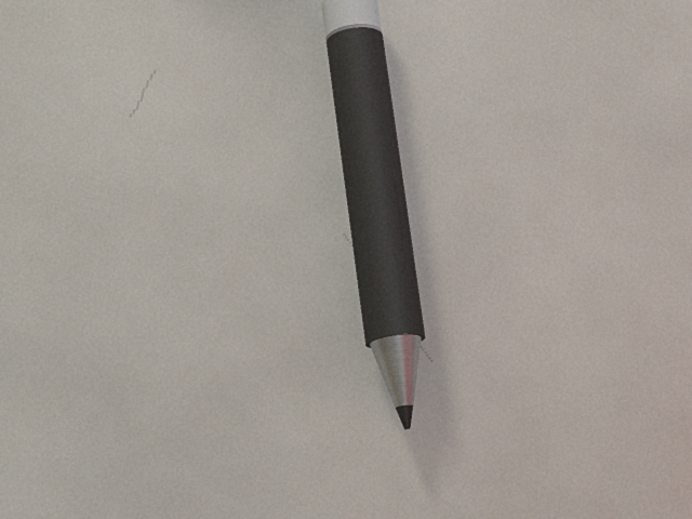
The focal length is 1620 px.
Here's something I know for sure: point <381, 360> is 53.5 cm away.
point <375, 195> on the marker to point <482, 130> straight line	5.6 cm.
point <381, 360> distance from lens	53.5 cm.
